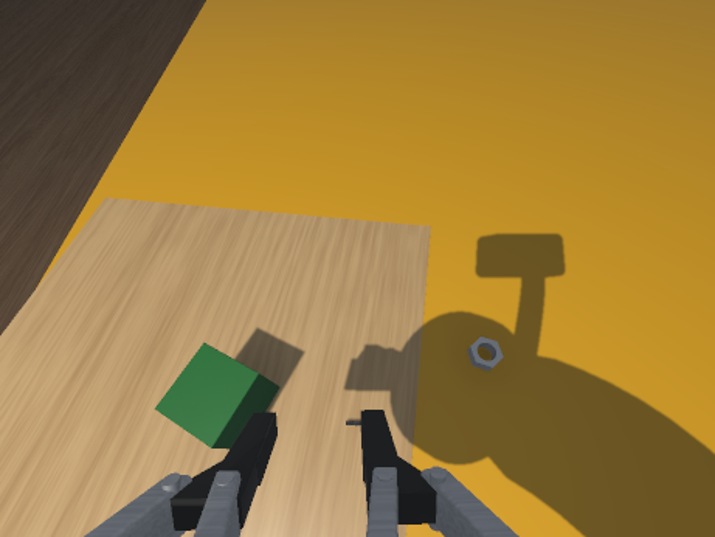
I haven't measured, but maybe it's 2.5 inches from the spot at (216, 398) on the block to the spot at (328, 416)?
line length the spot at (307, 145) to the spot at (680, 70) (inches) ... 17.7
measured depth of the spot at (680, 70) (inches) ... 14.9
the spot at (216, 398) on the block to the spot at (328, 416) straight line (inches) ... 2.9
